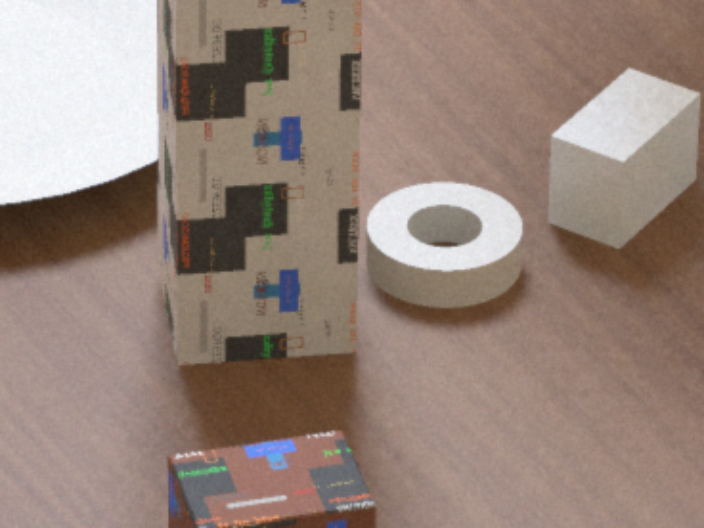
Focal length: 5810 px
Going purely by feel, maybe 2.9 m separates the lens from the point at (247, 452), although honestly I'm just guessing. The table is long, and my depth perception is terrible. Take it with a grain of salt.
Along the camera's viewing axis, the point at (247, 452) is 2.2 m out.
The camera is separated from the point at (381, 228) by 2.4 m.
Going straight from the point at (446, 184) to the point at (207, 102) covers 0.2 m.
